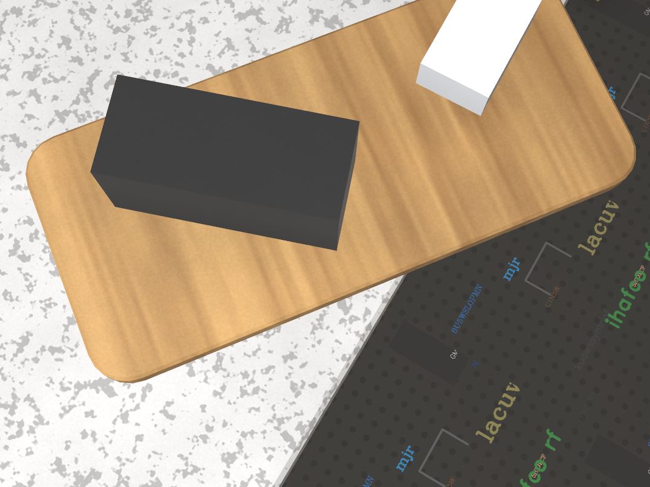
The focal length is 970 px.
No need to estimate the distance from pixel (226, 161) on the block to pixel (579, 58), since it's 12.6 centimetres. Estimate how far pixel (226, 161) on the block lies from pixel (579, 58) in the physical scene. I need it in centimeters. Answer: 12.6 centimetres
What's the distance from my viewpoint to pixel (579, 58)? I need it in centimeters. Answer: Roughly 31.7 centimetres
